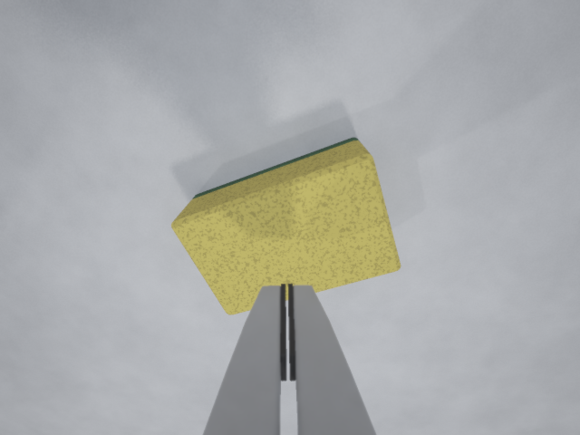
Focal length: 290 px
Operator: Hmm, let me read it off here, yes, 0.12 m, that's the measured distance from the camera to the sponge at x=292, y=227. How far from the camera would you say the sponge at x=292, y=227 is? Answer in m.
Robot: 0.12 m
